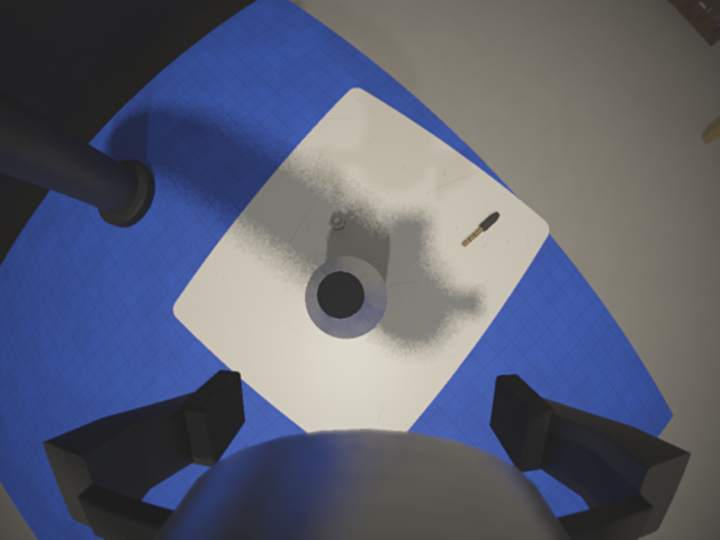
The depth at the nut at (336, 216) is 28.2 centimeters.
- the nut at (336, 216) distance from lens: 28.2 centimeters.
